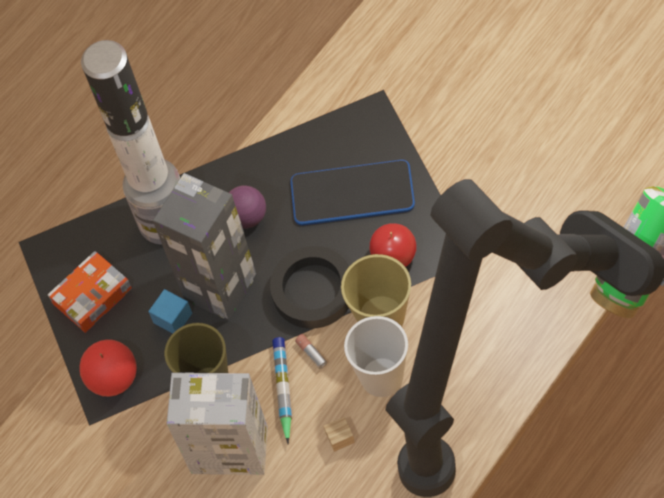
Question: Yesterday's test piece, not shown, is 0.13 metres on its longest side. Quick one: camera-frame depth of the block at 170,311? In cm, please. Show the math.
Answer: True span: about 4.6 cm
Edges: (156, 302), (184, 322)
Span in pixels = sqrt((184 - 156)^2 + (322 - 302)^2) = 34 px
Focal length: about 1680 px
Distance from the camera = focal length * true span / span in pixels = 1680 * 4.6 / 34 = 227.3 cm
